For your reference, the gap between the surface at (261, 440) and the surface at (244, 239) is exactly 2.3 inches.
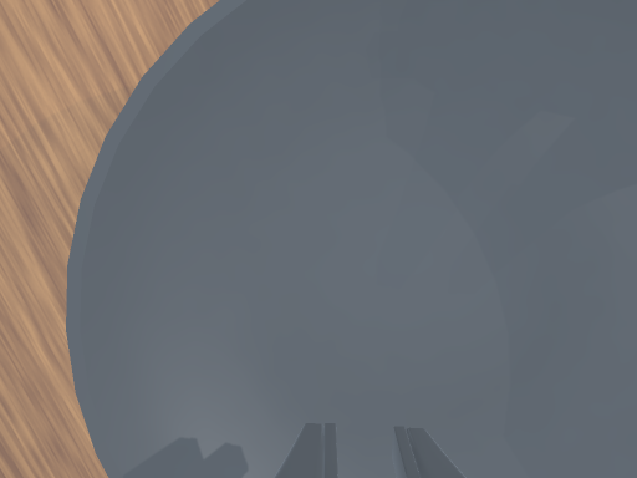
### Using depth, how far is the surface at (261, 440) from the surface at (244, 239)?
2.3 inches, going by the figure you gave.

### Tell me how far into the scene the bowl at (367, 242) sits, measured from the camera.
Depth: 5.9 inches.

